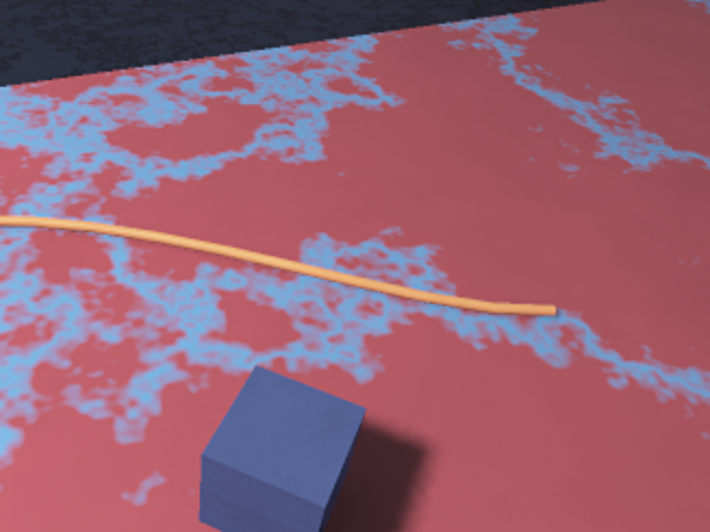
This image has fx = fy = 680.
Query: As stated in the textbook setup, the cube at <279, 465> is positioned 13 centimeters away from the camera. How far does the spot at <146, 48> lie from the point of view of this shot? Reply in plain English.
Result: 136.7 centimeters from the camera.
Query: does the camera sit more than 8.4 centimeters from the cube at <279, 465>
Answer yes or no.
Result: yes
